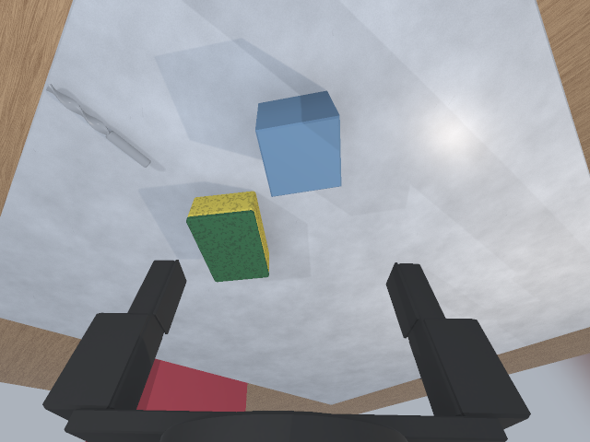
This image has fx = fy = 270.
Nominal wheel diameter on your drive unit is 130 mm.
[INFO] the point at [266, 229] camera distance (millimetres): 336
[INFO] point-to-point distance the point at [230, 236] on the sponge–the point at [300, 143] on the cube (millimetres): 135
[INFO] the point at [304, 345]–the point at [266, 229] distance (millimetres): 351
